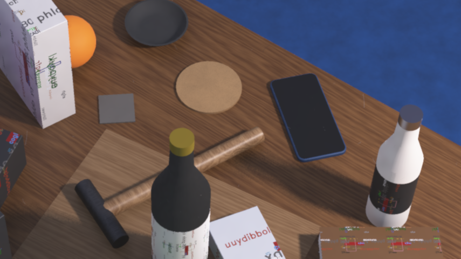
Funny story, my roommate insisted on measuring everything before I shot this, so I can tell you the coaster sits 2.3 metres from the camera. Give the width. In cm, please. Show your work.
Distance ~ 230.0 cm, as given
Edges: (176, 87), (241, 87)
Apparent size = 241 - 176 = 65 px
Focal length ~ 1260 px
True size = distance * apparent size / focal length = 230.0 * 65 / 1260 = 11.9 cm
